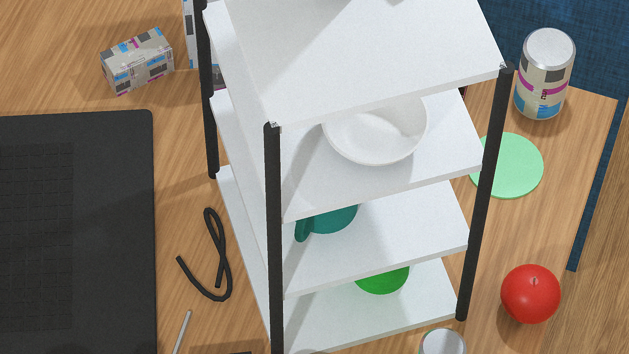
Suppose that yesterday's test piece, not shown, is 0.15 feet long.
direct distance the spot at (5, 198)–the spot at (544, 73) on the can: 2 feet
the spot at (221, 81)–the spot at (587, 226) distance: 3 feet
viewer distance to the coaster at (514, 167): 7 feet
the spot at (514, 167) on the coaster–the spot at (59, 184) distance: 2 feet
